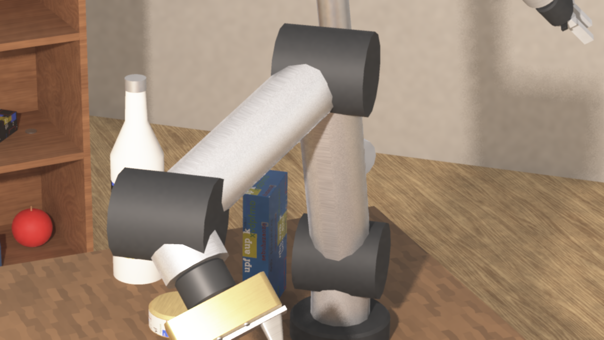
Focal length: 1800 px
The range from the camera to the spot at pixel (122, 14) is 5 m.
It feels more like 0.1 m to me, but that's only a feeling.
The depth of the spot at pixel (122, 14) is 5 m.
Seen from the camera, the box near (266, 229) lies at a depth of 2.4 m.
